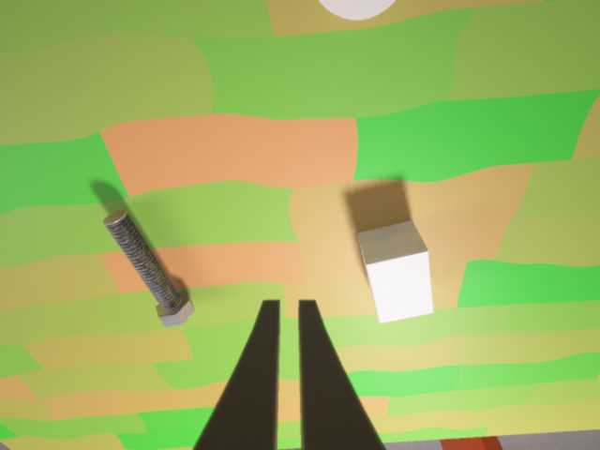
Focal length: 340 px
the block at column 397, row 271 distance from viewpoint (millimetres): 277
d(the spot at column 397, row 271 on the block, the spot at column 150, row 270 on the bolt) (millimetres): 214
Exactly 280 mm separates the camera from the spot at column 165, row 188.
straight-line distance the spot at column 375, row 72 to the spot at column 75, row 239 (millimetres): 291
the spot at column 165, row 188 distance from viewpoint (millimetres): 280
